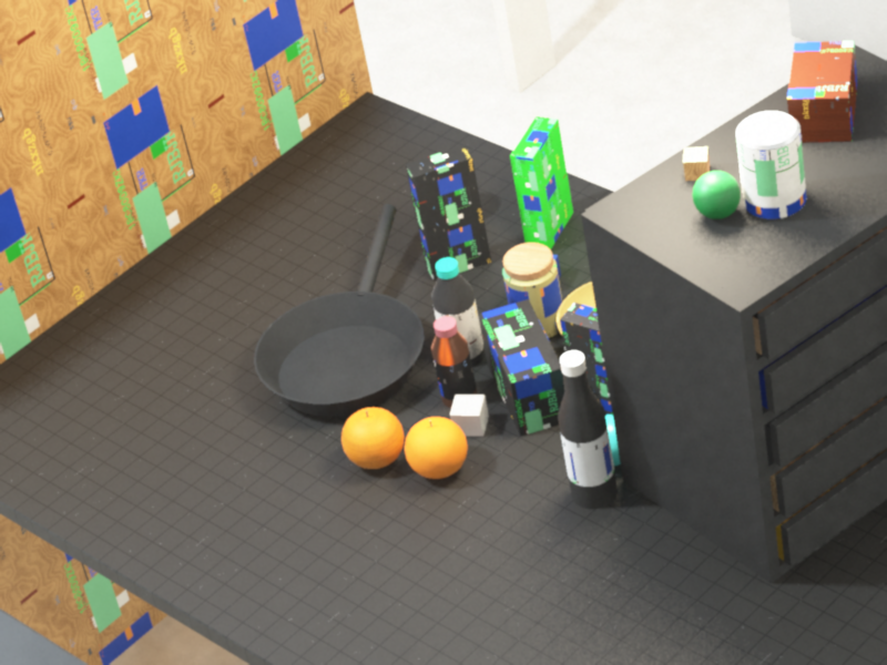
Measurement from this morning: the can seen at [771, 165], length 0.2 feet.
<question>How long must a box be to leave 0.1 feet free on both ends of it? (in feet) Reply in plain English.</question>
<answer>That comes to 0.4 feet.</answer>
